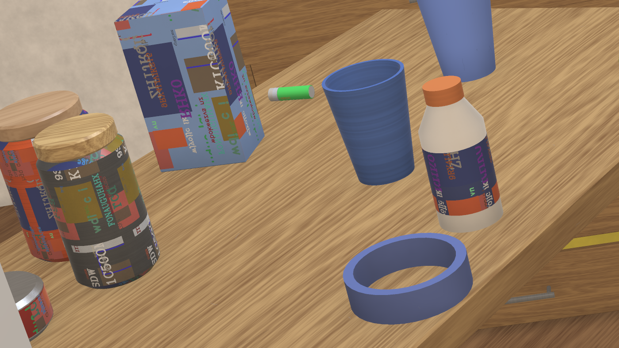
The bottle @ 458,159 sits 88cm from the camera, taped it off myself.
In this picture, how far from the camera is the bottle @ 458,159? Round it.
88cm
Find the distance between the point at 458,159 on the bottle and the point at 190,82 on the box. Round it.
roughly 30cm
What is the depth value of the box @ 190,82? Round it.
roughly 110cm
